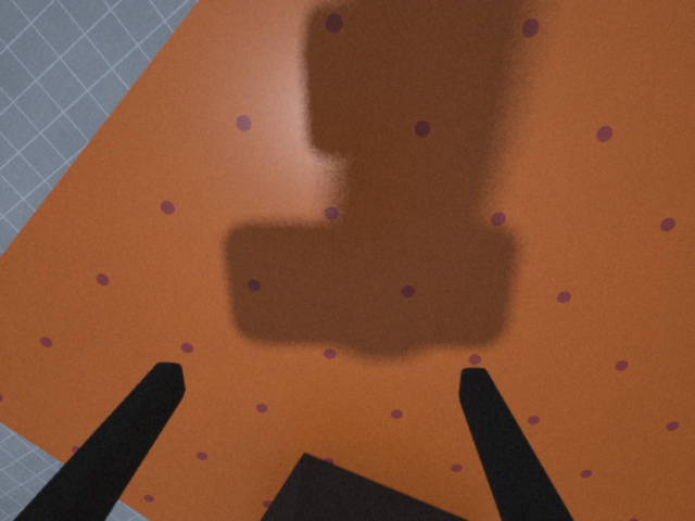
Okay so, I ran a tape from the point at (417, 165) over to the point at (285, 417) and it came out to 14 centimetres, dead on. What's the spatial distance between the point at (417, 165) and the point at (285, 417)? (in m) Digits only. 0.14
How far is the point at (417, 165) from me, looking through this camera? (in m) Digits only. 0.156
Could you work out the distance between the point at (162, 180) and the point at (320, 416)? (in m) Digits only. 0.134
